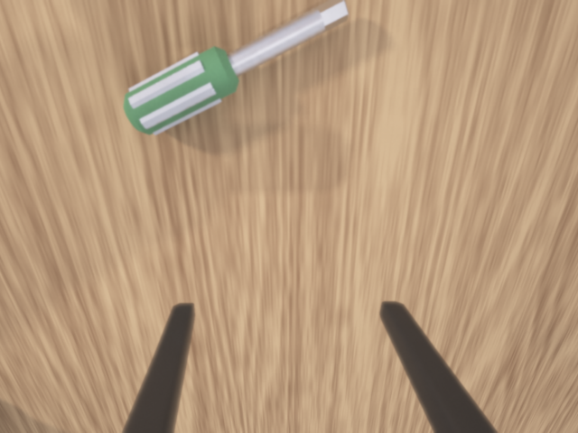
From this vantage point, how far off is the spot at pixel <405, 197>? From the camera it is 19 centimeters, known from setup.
The camera depth at the spot at pixel <405, 197> is 19 centimeters.
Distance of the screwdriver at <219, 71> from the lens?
Measured from the camera, the screwdriver at <219, 71> is 13.1 centimeters away.
